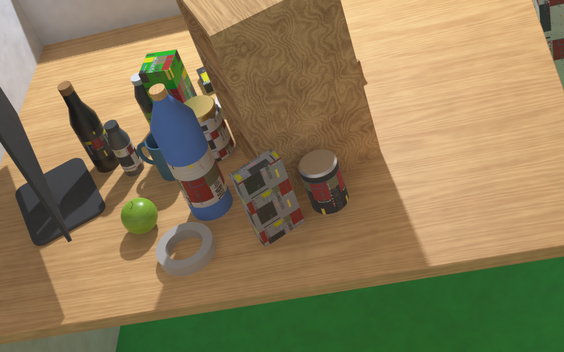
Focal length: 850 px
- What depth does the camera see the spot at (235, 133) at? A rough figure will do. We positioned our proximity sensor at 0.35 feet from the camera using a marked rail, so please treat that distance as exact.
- 6 feet
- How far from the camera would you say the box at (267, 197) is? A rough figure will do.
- 5 feet
